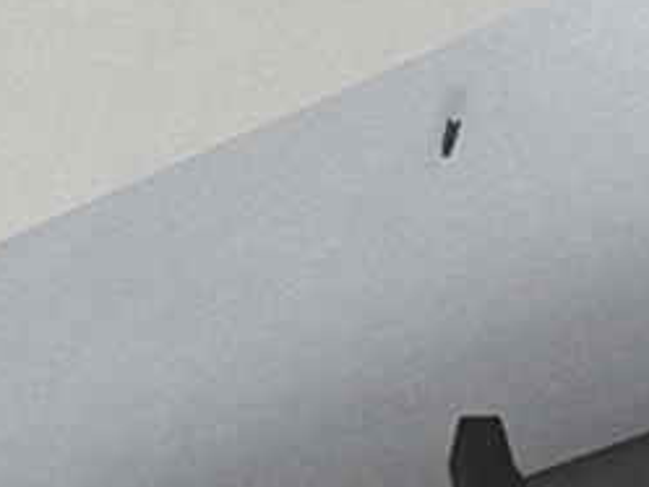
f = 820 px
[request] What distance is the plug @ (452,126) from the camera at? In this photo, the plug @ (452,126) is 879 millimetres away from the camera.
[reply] 879 millimetres
